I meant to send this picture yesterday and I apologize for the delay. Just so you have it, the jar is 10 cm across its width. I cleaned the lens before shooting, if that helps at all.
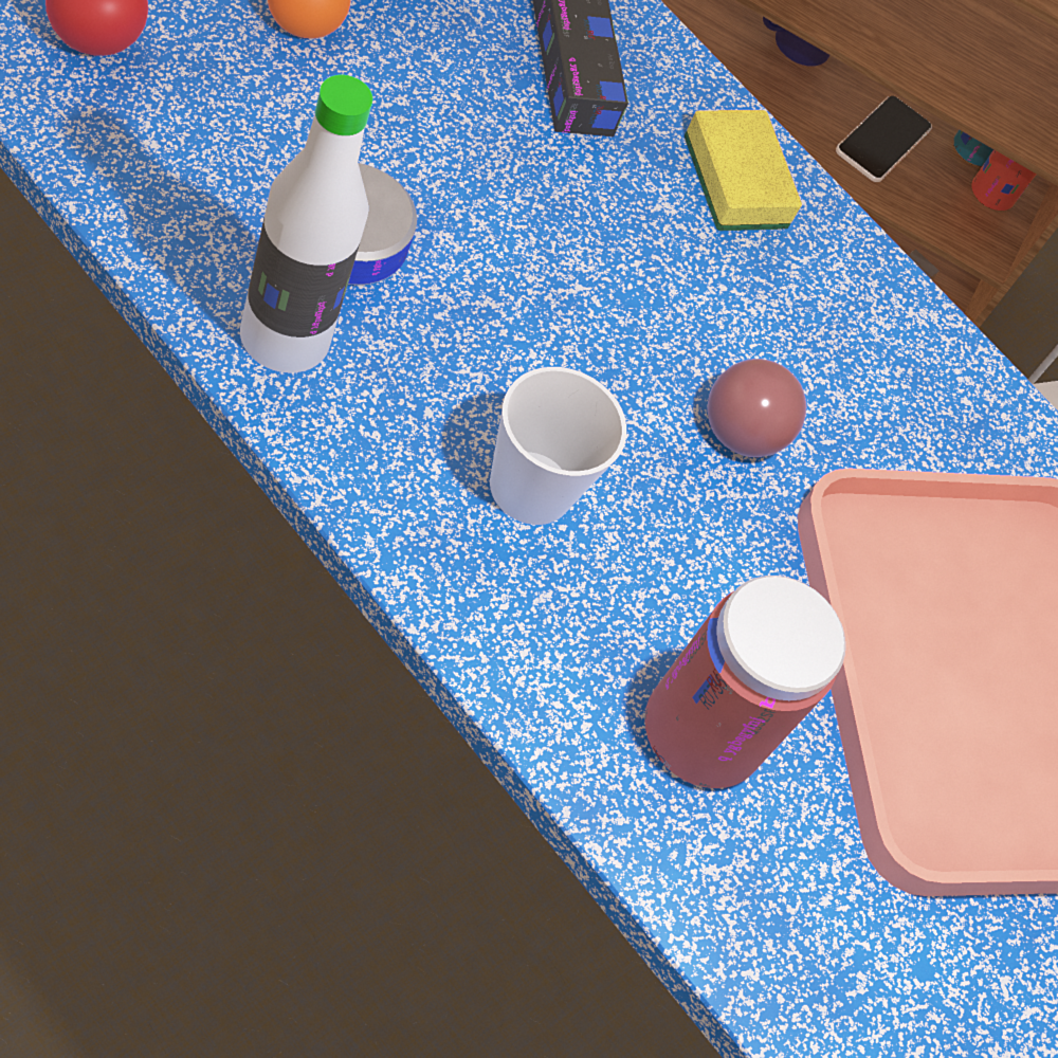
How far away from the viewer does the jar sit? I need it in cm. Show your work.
True size ≈ 10.0 cm (from the question)
Edge pixels: (694, 636), (794, 727)
Size in pixels = sqrt((794 - 694)^2 + (727 - 636)^2) = 135 px
Focal length ≈ 1860 px
Distance = focal length * true size / size in pixels = 1860 * 10.0 / 135 = 137.8 cm
